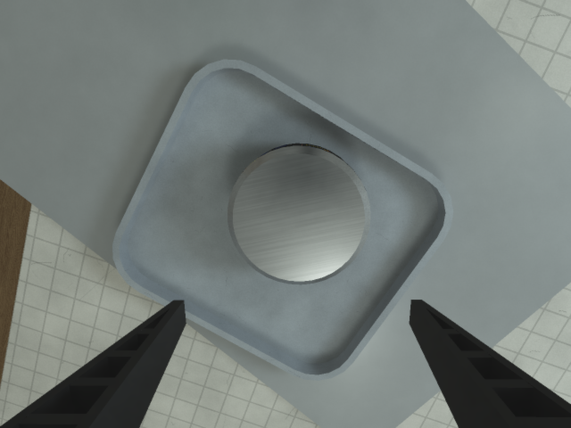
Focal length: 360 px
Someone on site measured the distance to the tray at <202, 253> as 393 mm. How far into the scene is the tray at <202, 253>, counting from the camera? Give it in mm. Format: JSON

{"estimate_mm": 393}

